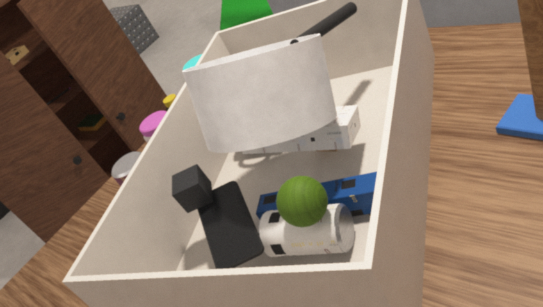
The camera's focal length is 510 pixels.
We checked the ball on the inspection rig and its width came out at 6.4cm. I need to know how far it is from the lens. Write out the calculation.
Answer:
Real size = 6.4 cm (as stated)
Edge pixels: (276, 201), (327, 201)
Size in the image = 327 − 276 = 51 px
Distance = focal length × real size / size in the image = 510 × 6.4 / 51 = 64.0 cm
